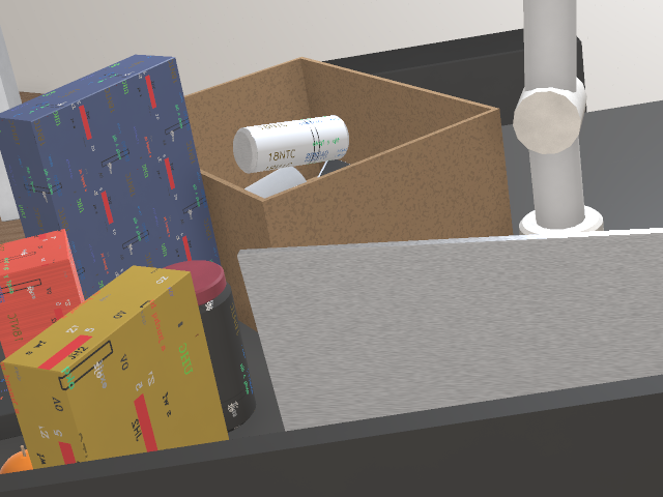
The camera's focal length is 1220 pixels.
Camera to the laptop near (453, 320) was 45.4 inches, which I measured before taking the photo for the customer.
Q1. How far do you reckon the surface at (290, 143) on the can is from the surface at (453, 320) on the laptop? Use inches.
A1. 26.2

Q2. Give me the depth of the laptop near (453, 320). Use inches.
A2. 45.4

